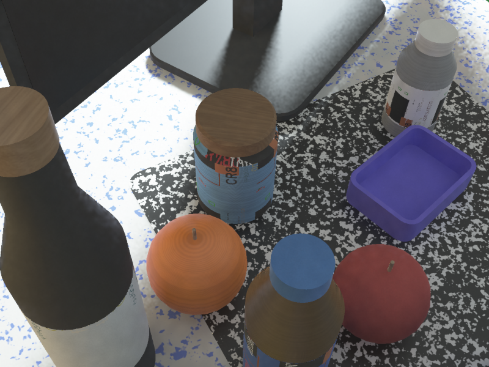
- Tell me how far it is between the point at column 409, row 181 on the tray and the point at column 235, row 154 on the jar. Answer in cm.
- around 17.1 cm
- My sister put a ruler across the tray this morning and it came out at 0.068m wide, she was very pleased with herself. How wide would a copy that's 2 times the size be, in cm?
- 13.6 cm
